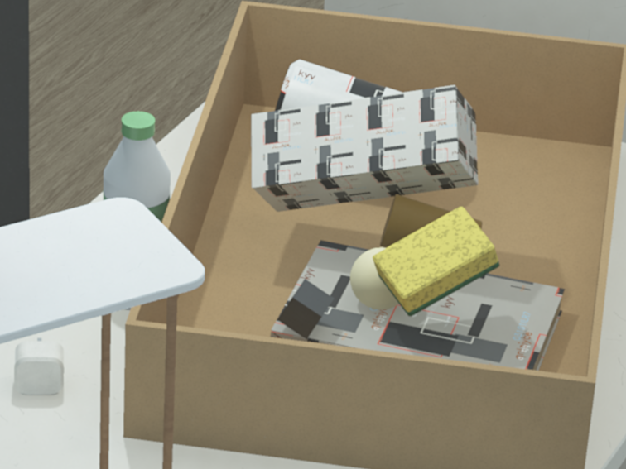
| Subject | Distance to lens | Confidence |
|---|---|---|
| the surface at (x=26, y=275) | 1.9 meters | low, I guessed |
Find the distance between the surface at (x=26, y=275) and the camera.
2.13 meters
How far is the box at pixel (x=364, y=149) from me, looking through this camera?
2.63 meters
